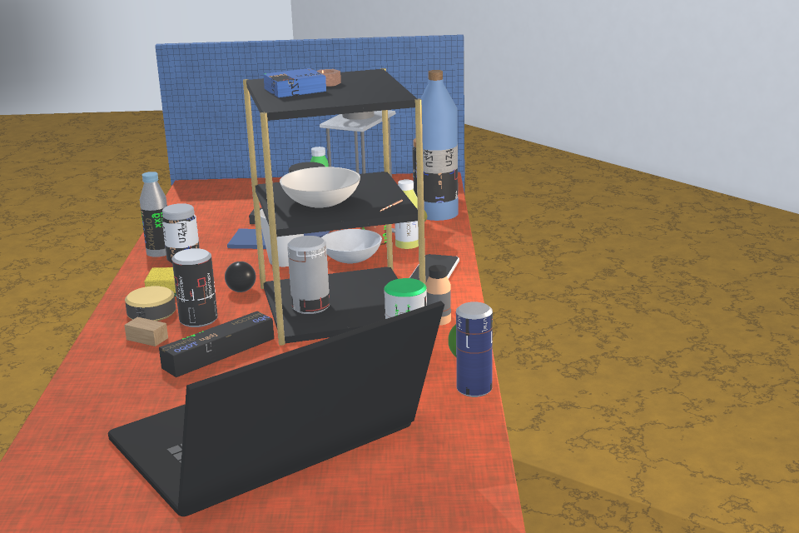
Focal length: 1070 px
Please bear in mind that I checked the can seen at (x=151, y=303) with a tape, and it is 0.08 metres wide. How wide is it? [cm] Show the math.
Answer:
Physical size ≈ 8.0 cm (from the question)
So the width is 8.0 cm.
